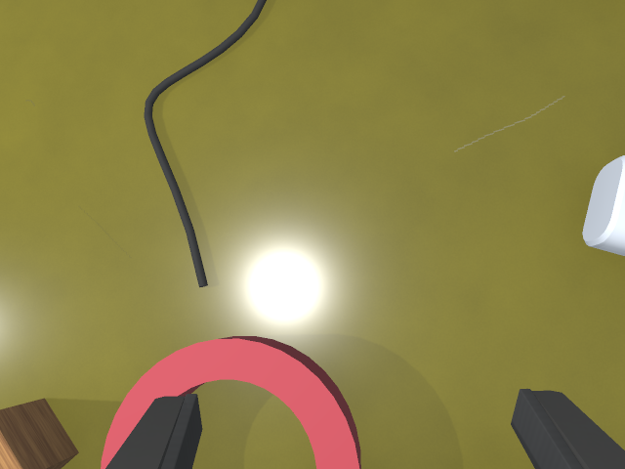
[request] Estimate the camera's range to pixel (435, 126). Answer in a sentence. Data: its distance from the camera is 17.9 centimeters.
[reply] The stated value is 17.9 centimeters.
